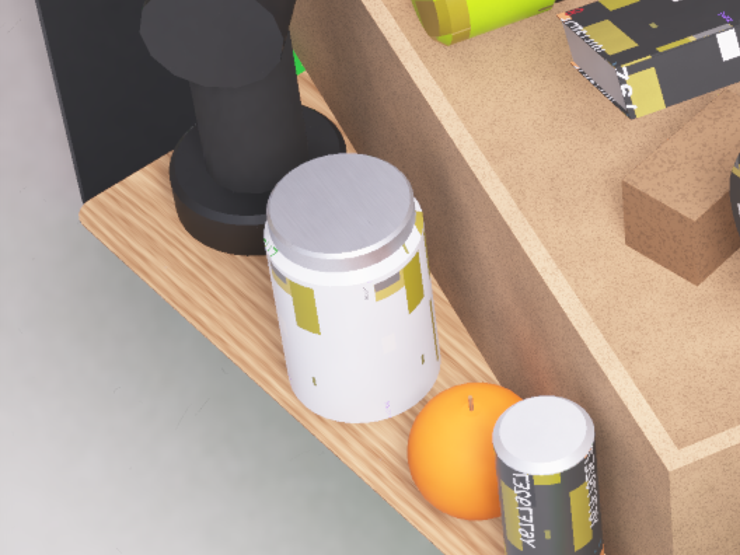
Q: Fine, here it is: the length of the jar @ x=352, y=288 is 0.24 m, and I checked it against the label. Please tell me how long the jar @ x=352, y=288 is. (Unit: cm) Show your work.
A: Physical size ~ 24.0 cm (your figure)
So the length is 24.0 cm.
